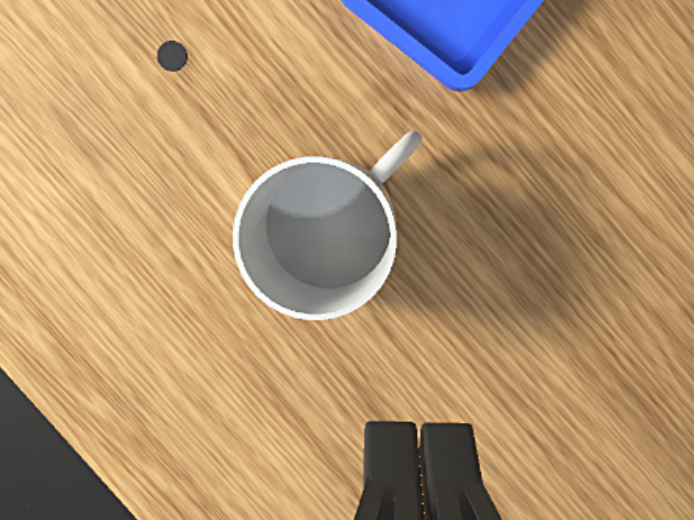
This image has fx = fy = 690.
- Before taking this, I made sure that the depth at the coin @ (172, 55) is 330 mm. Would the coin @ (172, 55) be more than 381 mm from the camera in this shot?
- no
